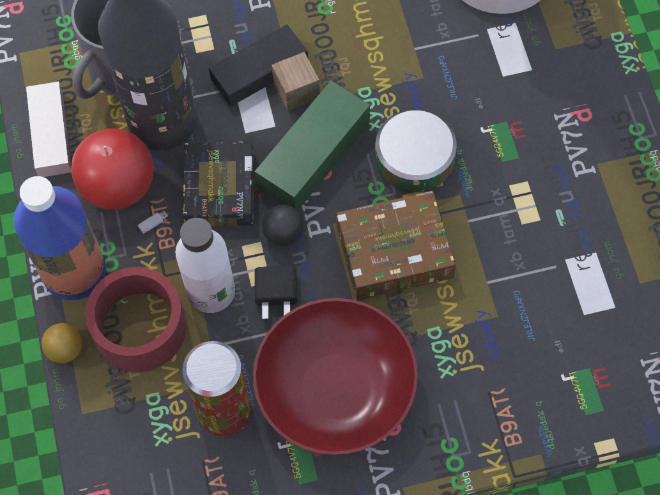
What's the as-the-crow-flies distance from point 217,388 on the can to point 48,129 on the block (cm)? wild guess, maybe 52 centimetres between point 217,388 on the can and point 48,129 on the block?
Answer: 40 centimetres.
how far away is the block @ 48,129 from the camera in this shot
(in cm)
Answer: 149 centimetres.
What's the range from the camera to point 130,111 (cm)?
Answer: 144 centimetres.
